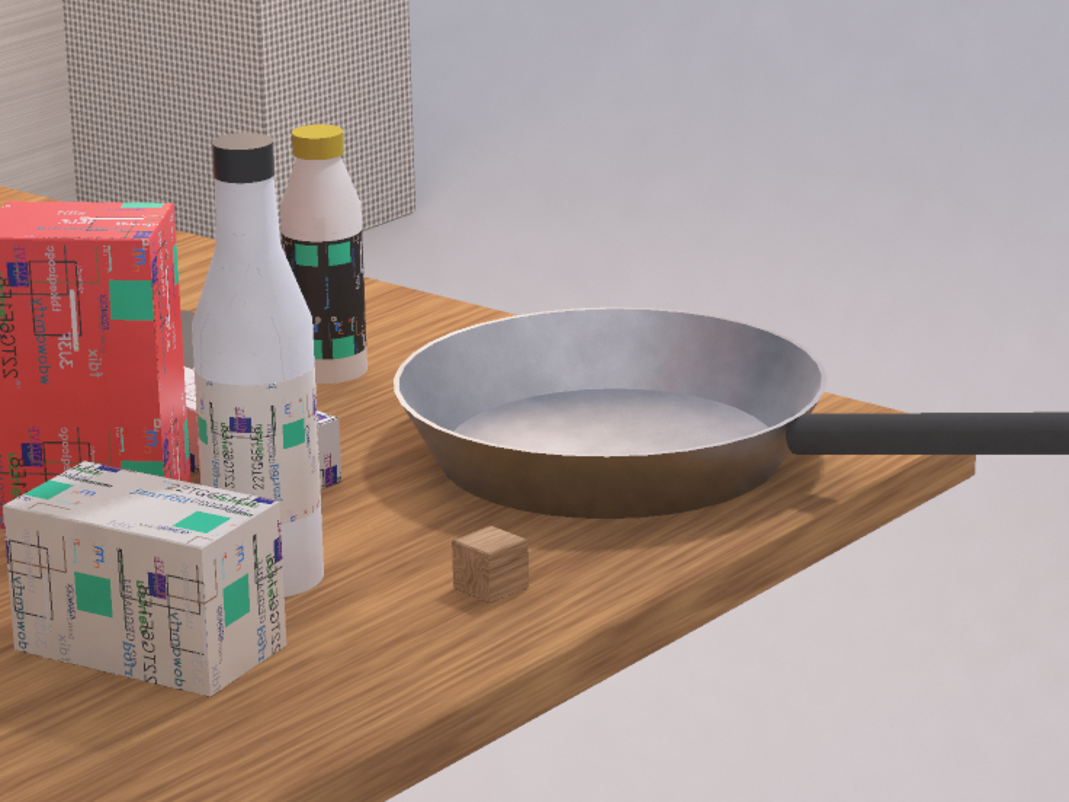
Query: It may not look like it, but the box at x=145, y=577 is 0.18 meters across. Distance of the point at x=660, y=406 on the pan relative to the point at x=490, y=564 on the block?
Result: 0.37 meters
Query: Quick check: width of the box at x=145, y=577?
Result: 0.18 meters
